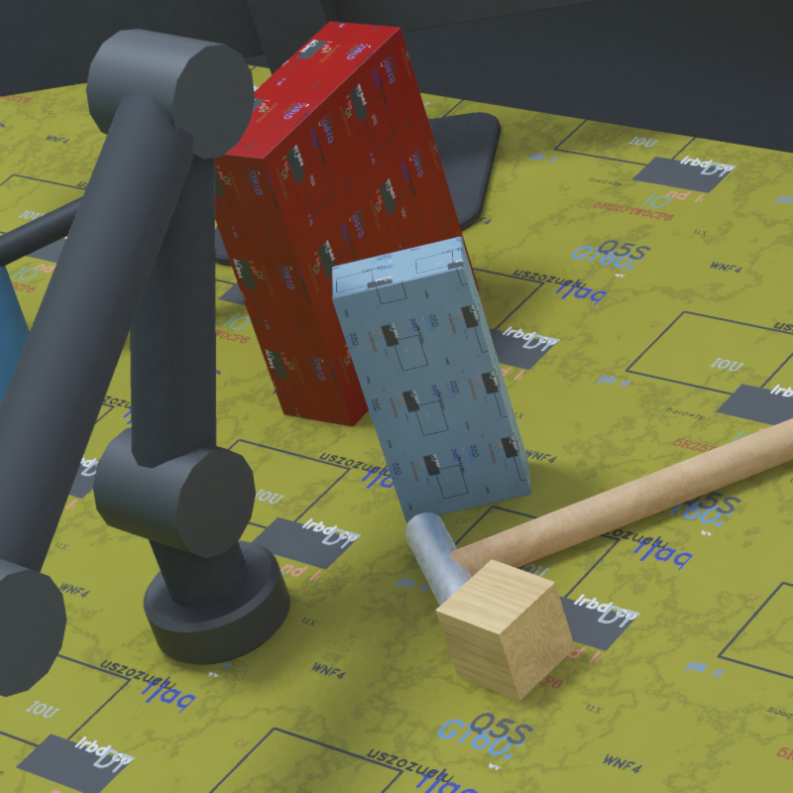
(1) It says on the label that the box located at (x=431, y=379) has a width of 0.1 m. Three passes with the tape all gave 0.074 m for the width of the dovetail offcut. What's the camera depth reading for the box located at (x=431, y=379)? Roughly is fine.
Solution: The depth is 2.2 m.
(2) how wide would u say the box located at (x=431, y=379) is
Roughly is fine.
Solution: 0.1 m wide.
